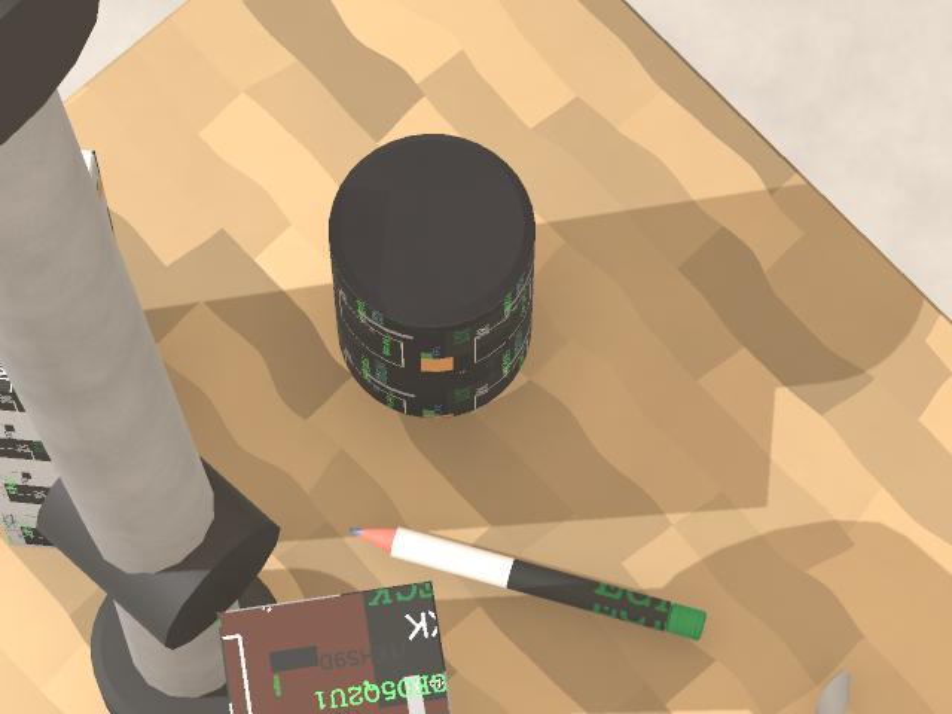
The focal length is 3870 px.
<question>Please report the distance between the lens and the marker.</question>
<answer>4.7 feet.</answer>
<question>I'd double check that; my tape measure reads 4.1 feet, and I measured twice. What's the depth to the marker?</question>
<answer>4.1 feet.</answer>
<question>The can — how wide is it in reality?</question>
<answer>0.2 feet.</answer>
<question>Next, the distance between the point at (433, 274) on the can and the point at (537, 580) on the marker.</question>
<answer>0.4 feet.</answer>
